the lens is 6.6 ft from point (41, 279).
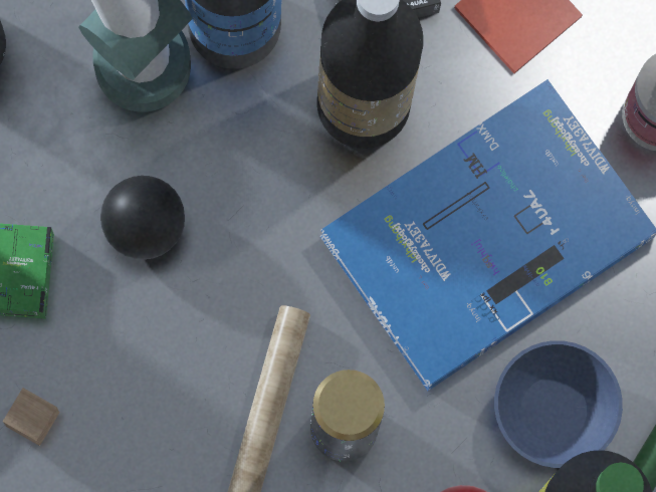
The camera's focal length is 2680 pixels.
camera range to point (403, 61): 6.2 ft.
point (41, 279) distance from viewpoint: 6.6 ft.
